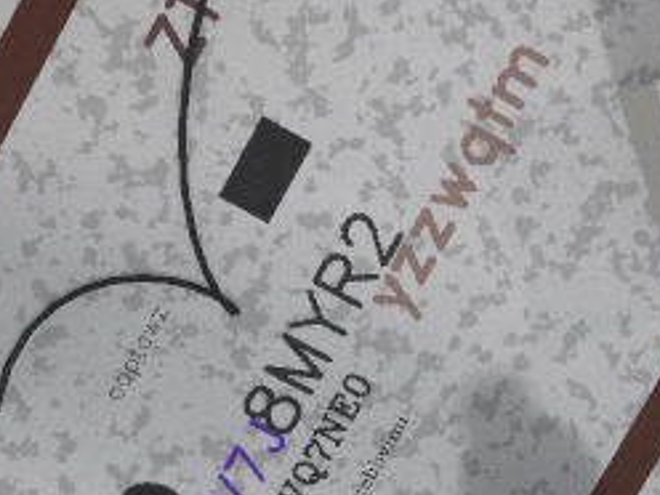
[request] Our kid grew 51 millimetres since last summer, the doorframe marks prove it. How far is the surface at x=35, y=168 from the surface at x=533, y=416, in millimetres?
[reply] 221
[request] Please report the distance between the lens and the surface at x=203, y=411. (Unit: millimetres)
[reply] 374
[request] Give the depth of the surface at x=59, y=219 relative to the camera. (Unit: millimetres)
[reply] 371
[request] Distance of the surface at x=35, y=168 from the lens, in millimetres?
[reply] 369
